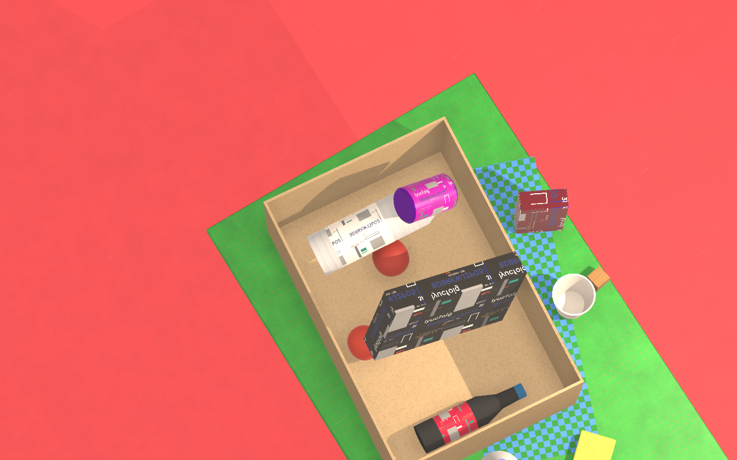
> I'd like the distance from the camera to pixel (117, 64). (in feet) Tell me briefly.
About 19.9 ft.
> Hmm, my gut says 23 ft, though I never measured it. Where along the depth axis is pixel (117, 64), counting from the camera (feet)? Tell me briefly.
19.9 ft or so.
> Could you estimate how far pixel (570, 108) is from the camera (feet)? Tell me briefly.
19.8 ft, roughly.
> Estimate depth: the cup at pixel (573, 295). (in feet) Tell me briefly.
I'd estimate 17.3 ft.
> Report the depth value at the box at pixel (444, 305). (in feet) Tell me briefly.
Depth: 16.4 ft.
